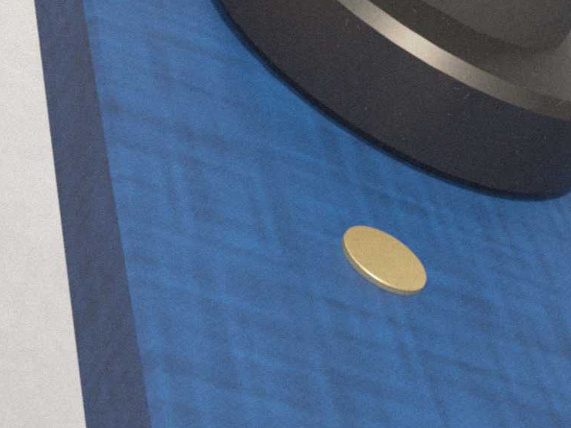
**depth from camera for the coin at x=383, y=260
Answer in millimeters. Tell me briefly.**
Looks like 455 mm.

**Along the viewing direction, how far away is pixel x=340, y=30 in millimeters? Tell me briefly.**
Pixel x=340, y=30 sits about 495 mm away.

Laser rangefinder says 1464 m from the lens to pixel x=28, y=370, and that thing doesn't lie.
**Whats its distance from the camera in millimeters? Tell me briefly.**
That 1464 m doesn't fit this picture. I'd estimate 1464 mm.

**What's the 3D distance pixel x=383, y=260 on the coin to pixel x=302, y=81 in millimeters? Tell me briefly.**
Roughly 72 mm in a straight line.

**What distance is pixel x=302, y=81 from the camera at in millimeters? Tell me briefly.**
About 504 mm.

